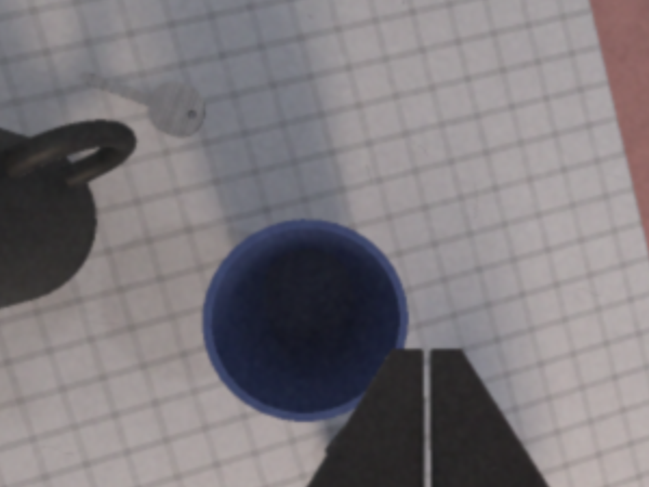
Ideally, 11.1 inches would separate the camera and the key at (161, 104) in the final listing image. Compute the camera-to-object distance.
About 13.2 inches.
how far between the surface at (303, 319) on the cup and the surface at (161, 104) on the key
About 4.6 inches.
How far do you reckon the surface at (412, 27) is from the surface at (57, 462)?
About 10.4 inches.
